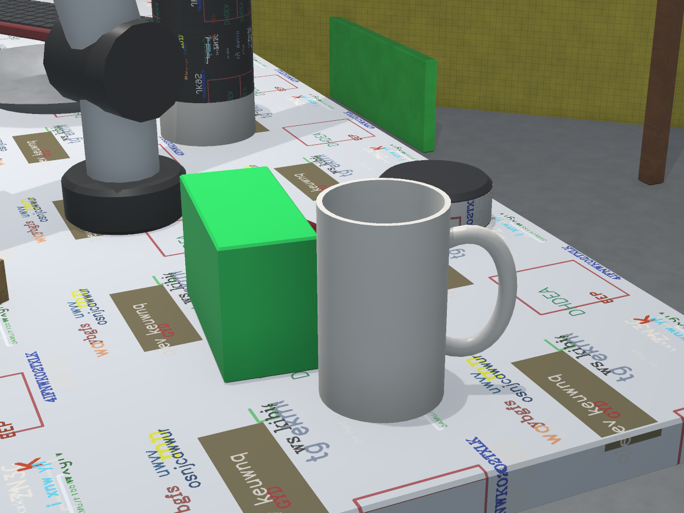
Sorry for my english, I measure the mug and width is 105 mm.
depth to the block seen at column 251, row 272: 605 mm
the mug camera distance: 560 mm
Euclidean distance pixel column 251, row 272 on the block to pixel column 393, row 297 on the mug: 88 mm
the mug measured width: 105 mm
